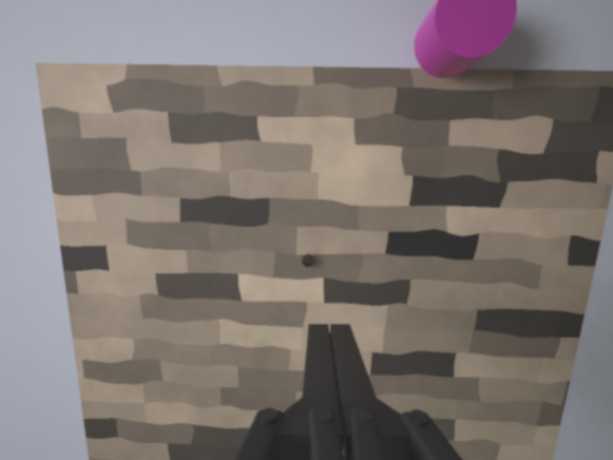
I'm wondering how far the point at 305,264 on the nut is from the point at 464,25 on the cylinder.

I get 0.189m.

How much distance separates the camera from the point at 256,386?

Its depth is about 0.274m.

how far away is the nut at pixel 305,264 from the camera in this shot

Roughly 0.245m from the viewpoint.

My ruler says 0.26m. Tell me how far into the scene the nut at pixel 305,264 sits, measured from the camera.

The stated value is 0.26m.

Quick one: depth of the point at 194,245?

The depth is 0.266m.

